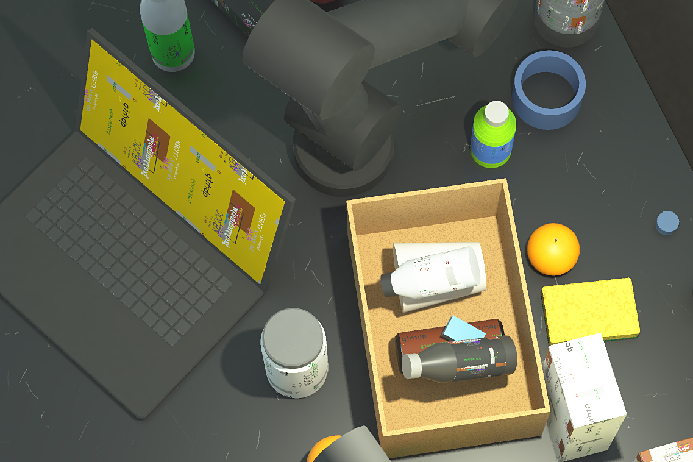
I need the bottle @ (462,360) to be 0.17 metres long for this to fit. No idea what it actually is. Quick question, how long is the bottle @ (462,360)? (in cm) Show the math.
Depth ≈ 214.8 cm
Edges: (401, 367), (516, 353)
Span in pixels = √((516 − 401)² + (367 − 353)²) = 116 px
Focal length ≈ 1800 px
Actual span = depth × span in pixels ÷ focal length = 214.8 × 116 ÷ 1800 = 13.8 cm
